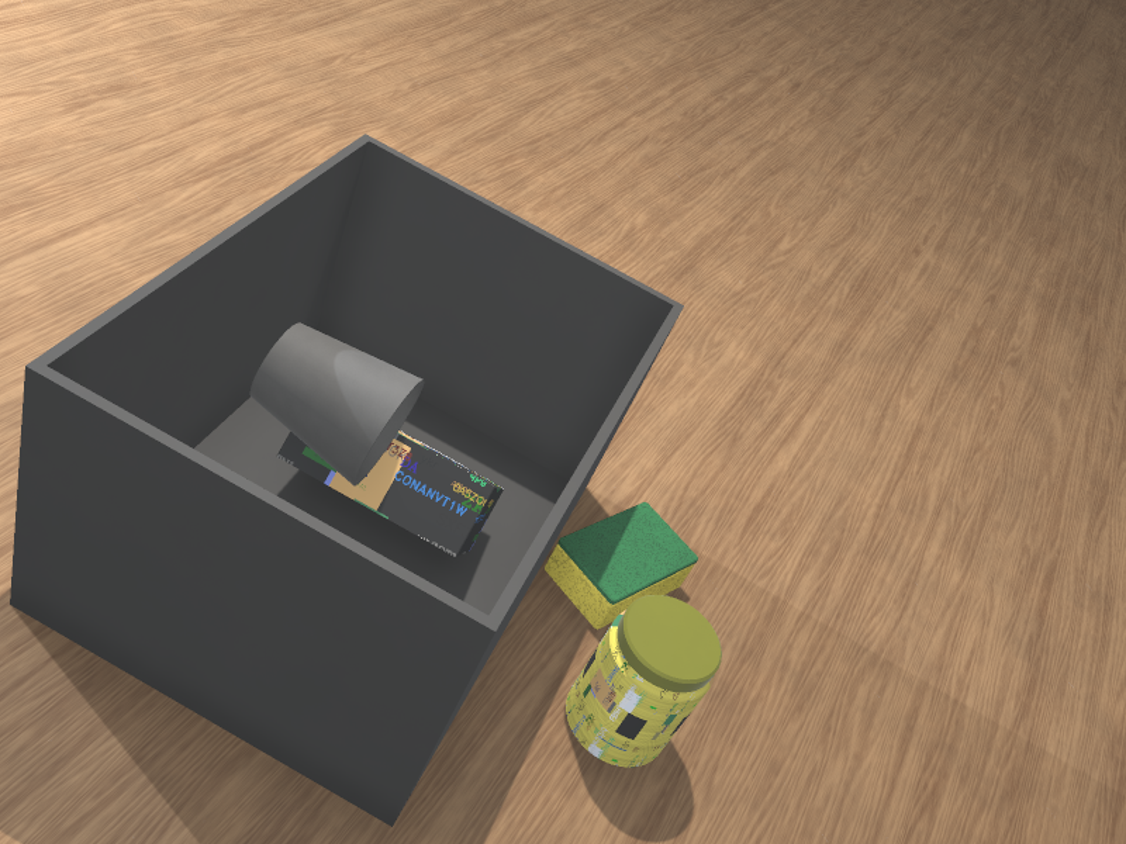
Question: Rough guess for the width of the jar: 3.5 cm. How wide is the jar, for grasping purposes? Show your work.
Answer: Distance ≈ 80.3 cm
Endpoints: (597, 647), (689, 715)
Apparent span = √((689 - 597)² + (715 - 647)²) = 114 px
Focal length ≈ 1130 px
Real span = distance · apparent span / focal length = 80.3 · 114 / 1130 = 8.1 cm
